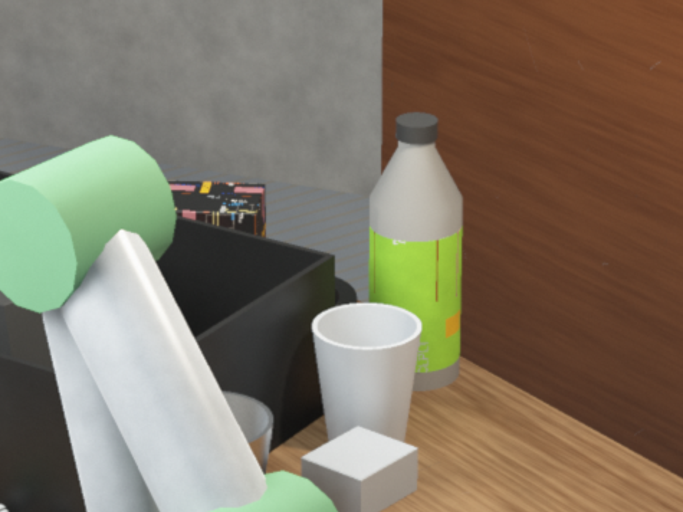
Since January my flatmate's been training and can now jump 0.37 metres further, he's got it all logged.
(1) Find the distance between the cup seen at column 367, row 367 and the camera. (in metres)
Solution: 2.13
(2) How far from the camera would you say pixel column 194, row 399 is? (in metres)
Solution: 1.63
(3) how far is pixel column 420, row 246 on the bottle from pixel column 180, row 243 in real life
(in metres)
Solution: 0.18
